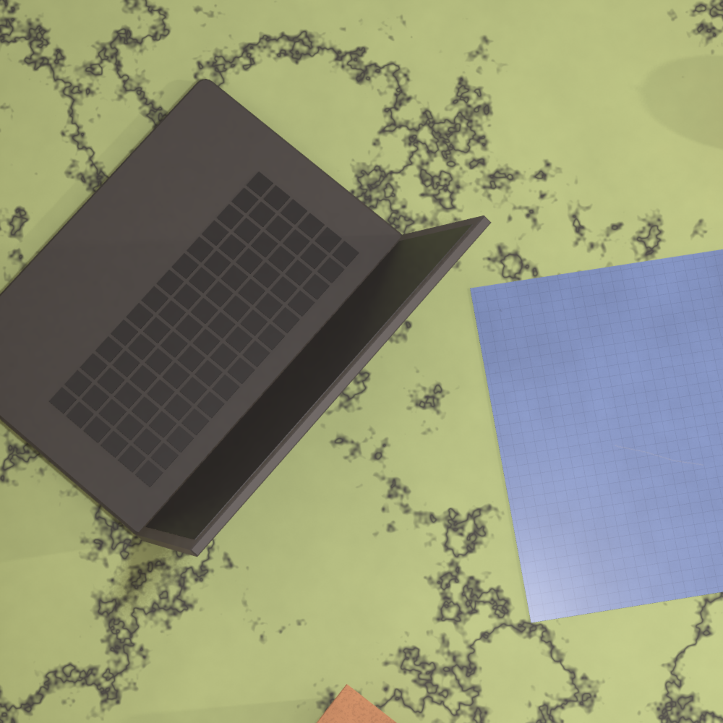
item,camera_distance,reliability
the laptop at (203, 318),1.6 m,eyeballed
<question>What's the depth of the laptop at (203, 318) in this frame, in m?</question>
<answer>Maybe 1.93 m.</answer>
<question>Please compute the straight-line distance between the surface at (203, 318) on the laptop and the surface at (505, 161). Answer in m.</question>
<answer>Somewhere around 0.29 m.</answer>
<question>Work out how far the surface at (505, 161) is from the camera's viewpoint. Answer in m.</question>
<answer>The surface at (505, 161) sits about 1.98 m away.</answer>
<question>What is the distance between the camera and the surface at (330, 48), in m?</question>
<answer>Roughly 2.01 m from the viewpoint.</answer>
